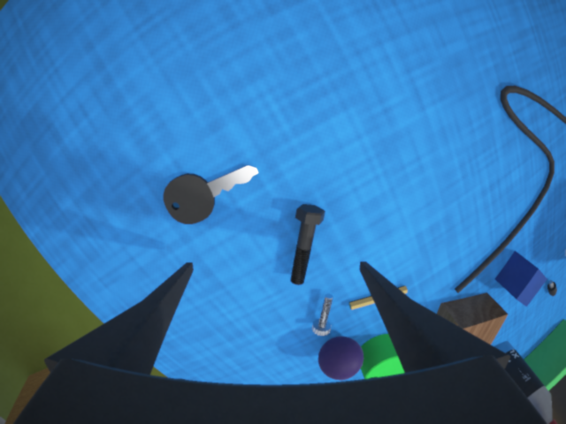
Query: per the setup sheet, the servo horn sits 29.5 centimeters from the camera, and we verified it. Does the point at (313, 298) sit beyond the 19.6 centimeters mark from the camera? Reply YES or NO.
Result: NO
